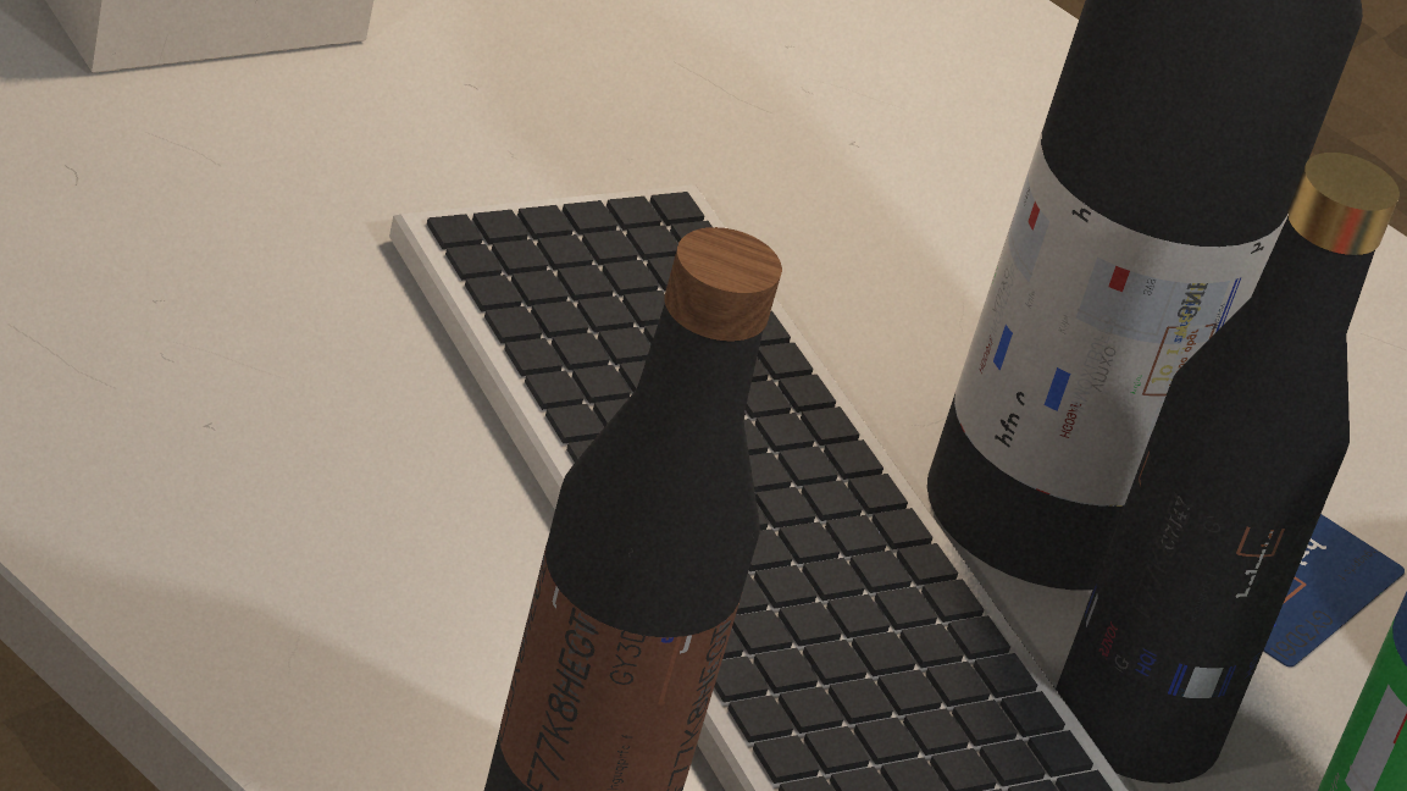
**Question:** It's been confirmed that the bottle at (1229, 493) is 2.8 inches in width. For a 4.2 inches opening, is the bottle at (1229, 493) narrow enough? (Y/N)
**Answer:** Y.

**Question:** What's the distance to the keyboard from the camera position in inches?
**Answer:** 60.1

